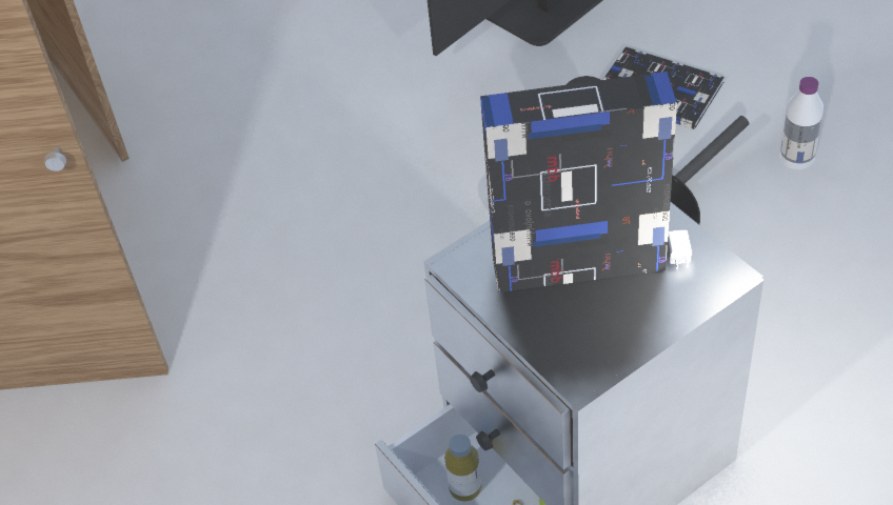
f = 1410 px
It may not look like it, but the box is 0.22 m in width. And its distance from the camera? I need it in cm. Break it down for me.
True size: about 22.0 cm (as stated)
Endpoints: (487, 194), (672, 170)
Size in pixels = sqrt((672 - 487)^2 + (194 - 170)^2) = 187 px
Distance from the camera = focal length * true size / size in pixels = 1410 * 22.0 / 187 = 165.9 cm
